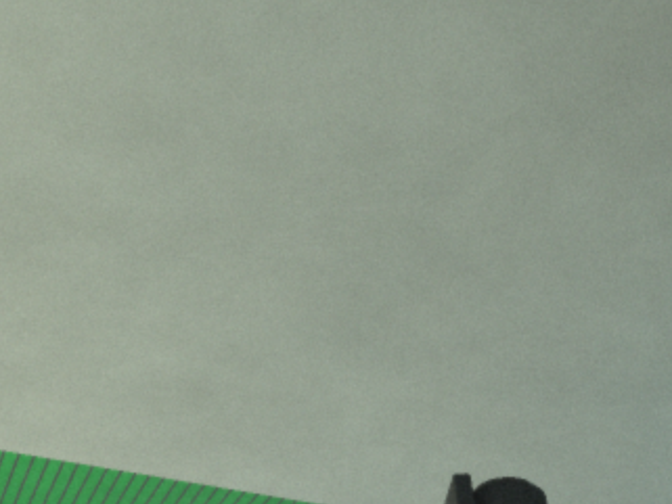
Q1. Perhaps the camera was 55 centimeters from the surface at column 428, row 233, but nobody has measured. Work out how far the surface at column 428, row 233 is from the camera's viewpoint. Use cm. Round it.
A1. Roughly 35 centimeters from the viewpoint.

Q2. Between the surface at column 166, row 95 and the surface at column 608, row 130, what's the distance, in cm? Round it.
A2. Straight line: 14 centimeters.

